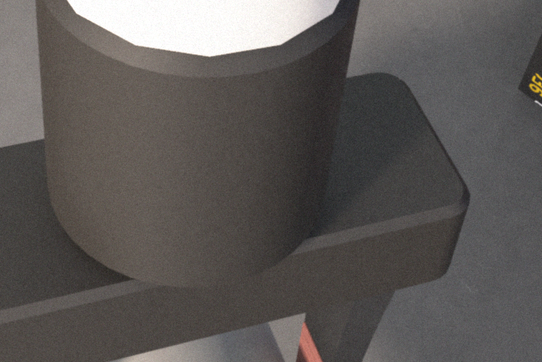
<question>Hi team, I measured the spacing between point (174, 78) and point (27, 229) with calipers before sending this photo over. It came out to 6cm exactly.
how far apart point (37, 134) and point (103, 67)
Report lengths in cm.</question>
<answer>29.5 centimeters</answer>
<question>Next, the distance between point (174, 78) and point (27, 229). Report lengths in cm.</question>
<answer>6 centimeters</answer>
